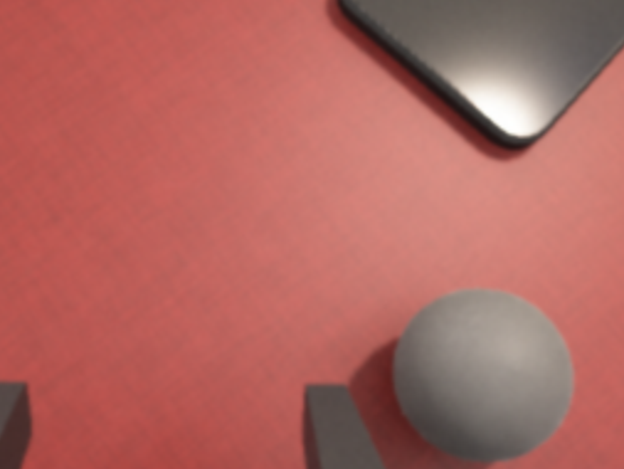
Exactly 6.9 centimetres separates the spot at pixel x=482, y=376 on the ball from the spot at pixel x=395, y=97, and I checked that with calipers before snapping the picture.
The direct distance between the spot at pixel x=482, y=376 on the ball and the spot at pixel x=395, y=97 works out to 6.9 centimetres.
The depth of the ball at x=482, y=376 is 12.5 centimetres.
